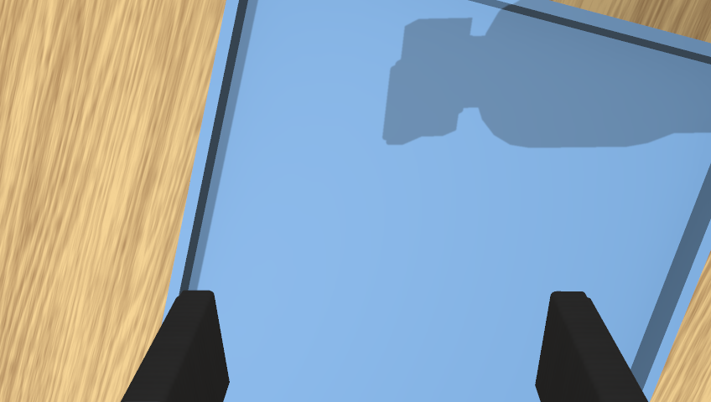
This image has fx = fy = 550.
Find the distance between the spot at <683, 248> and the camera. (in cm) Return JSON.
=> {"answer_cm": 19.3}
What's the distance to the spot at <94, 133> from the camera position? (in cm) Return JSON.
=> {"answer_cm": 19.9}
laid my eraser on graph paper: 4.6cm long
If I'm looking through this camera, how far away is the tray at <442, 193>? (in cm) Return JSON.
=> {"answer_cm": 19.6}
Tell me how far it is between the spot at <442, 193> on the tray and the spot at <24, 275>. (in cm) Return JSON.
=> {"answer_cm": 16.3}
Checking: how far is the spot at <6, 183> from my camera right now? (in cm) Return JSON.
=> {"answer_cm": 20.4}
